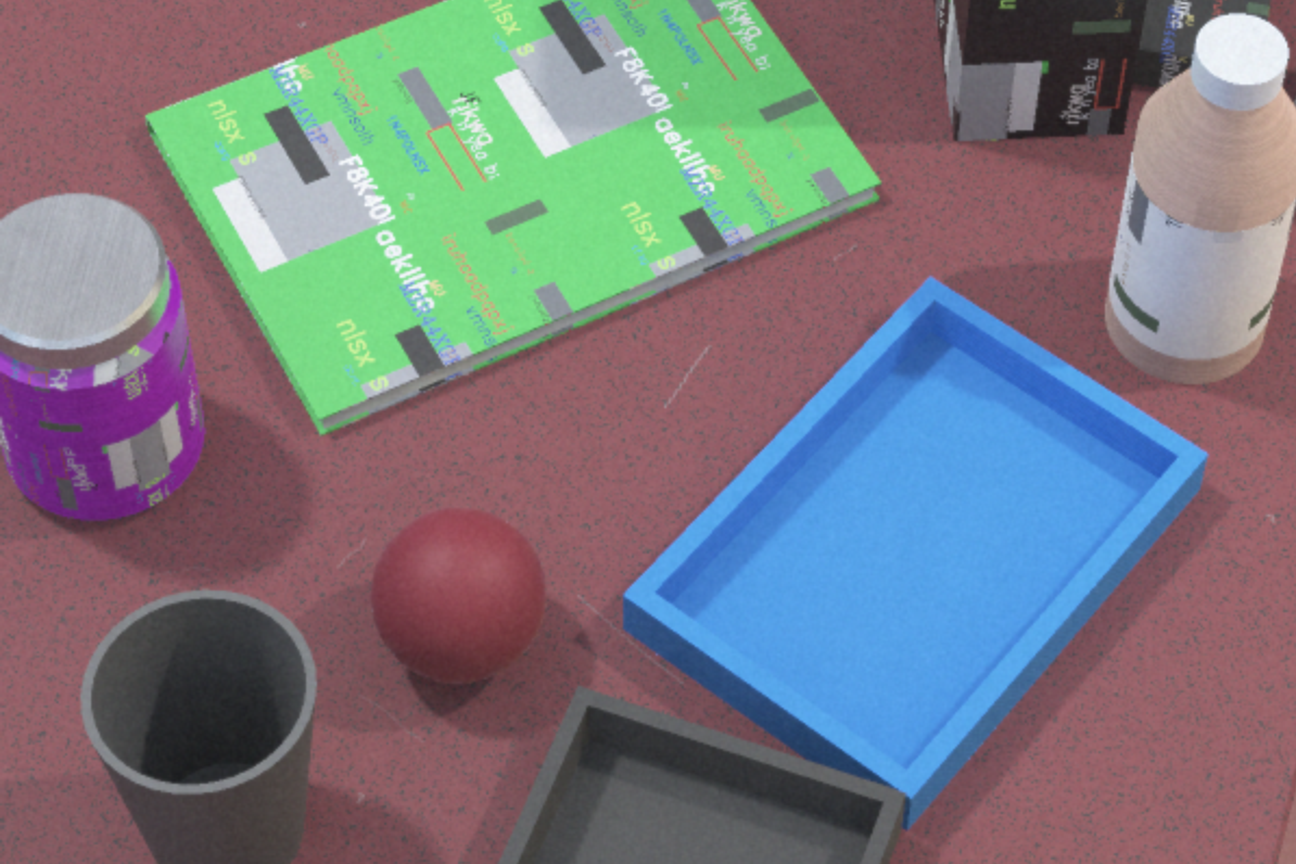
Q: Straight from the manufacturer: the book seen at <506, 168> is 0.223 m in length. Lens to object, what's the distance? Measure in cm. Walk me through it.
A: True span ≈ 22.3 cm (as stated)
Edges: (231, 276), (781, 44)
Span in the image = sqrt((781 - 231)^2 + (276 - 44)^2) = 597 px
Focal length ≈ 3440 px
Depth = focal length * true span / span in the image = 3440 * 22.3 / 597 = 128.5 cm
